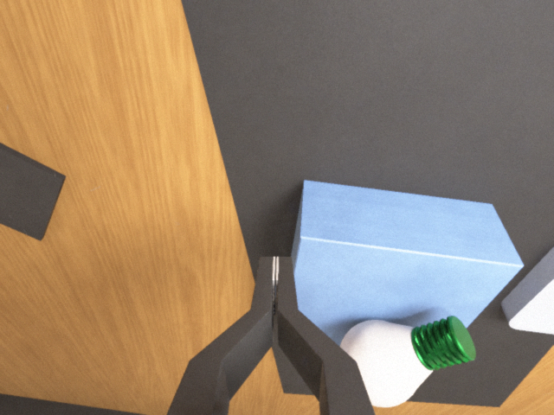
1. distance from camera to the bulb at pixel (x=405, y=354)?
204 mm
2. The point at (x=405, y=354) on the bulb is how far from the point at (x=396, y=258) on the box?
58 mm
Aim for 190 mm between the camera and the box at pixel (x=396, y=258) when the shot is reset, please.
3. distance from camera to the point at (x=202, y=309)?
363 mm
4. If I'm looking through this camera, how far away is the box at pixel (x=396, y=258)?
199 mm
